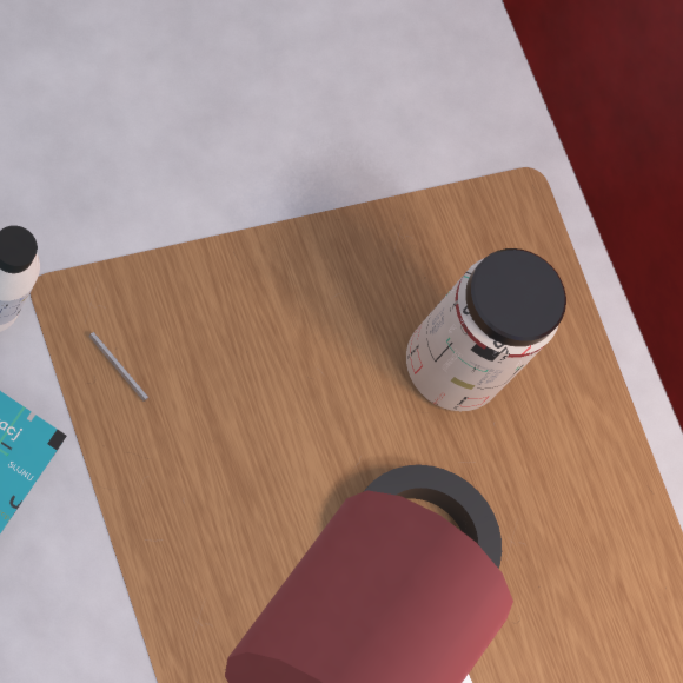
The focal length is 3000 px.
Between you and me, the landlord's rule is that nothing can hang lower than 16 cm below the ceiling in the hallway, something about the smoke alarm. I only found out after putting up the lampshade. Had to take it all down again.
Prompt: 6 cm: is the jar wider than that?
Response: yes

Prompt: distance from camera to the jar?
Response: 204 cm

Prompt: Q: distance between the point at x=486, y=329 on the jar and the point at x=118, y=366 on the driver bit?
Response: 26 cm

